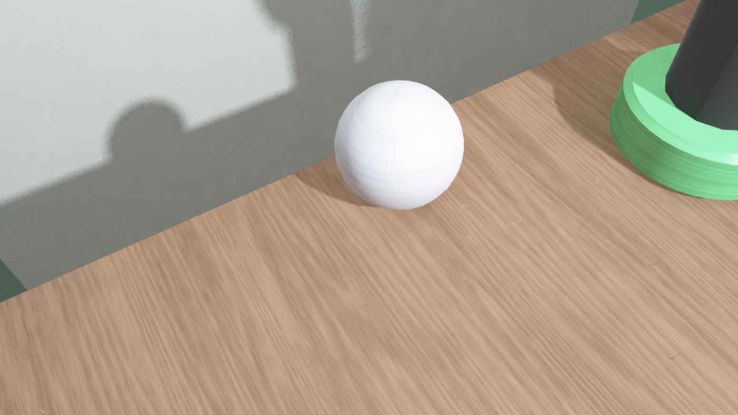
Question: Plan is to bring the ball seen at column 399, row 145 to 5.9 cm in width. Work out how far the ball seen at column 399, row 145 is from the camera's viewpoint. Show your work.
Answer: Real size ≈ 6.4 cm
Opposite edges: (345, 181), (452, 109)
Size in pixels = sqrt((452 - 345)^2 + (181 - 109)^2) = 129 px
Focal length ≈ 610 px
Depth = focal length * real size / size in pixels = 610 * 6.4 / 129 = 30.3 cm
